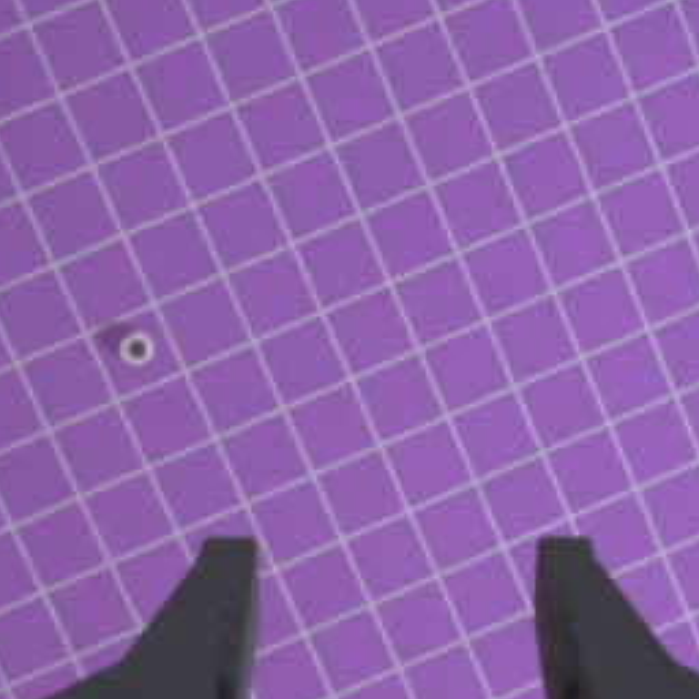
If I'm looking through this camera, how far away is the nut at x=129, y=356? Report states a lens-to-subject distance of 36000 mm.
It looks closer to 422 mm, so I'd double-check that 36000 mm.
